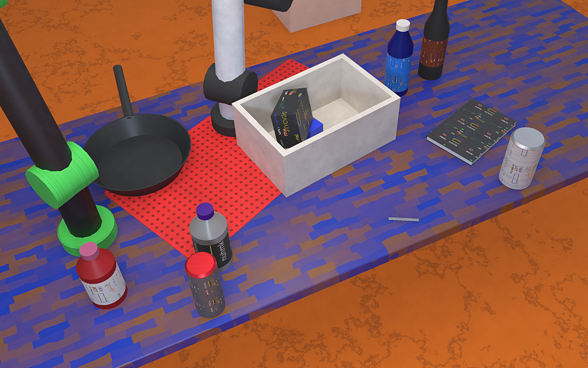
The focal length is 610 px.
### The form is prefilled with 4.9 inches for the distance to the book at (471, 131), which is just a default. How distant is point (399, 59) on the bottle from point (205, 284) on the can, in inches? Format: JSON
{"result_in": 28.3}

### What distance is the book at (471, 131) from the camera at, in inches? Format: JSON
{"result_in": 54}

